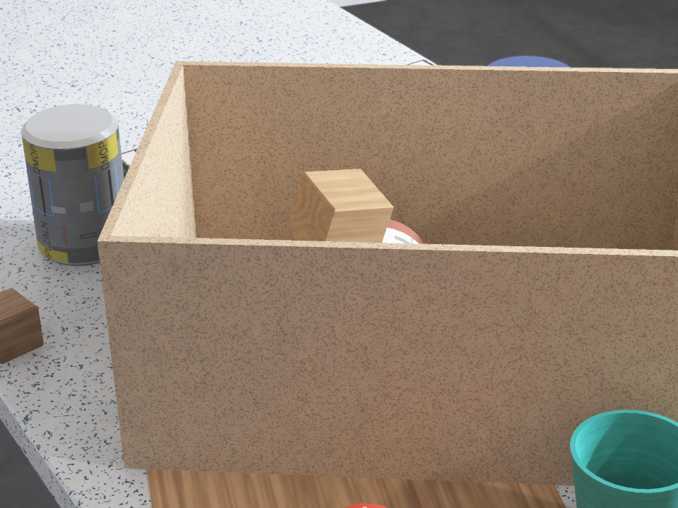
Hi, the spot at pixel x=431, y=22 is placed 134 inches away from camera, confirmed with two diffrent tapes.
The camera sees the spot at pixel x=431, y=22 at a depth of 134 inches.
